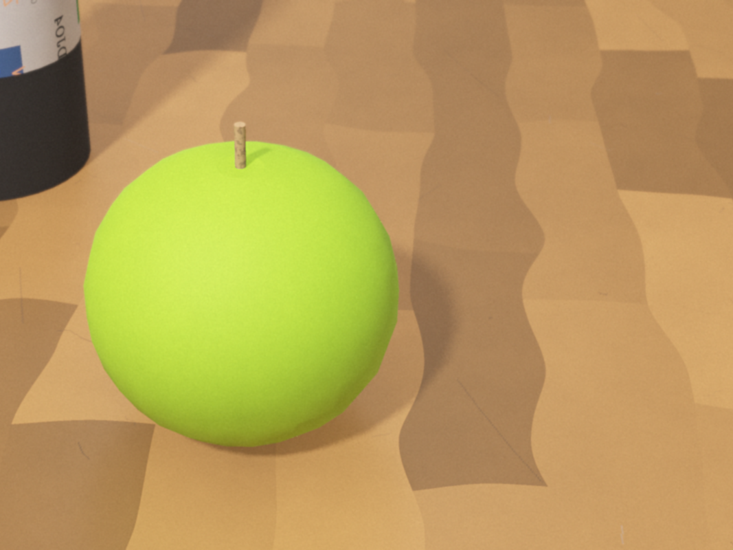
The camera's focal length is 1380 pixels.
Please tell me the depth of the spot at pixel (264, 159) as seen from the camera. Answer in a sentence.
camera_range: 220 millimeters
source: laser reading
In camera coordinates, the spot at pixel (264, 159) has a depth of 220 millimeters.
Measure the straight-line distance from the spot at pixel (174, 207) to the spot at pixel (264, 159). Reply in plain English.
Straight-line distance, the spot at pixel (174, 207) to the spot at pixel (264, 159): 18 millimeters.
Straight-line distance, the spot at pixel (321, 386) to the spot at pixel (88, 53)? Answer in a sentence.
In the real scene, the spot at pixel (321, 386) and the spot at pixel (88, 53) are separated by 180 millimeters, point to point.
